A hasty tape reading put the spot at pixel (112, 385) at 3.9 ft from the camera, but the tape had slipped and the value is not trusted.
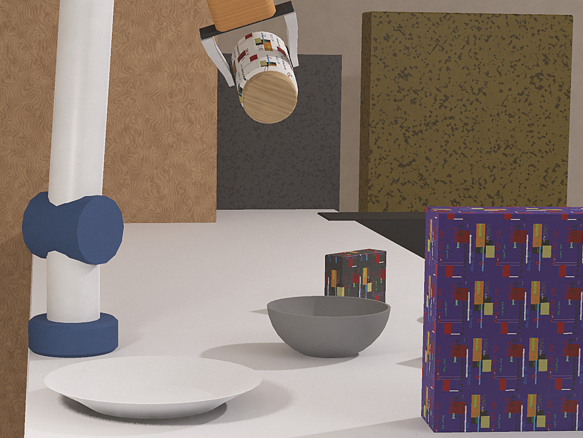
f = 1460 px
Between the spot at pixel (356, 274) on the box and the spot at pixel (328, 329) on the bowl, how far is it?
1.1 ft

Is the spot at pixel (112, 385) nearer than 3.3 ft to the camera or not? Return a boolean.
false

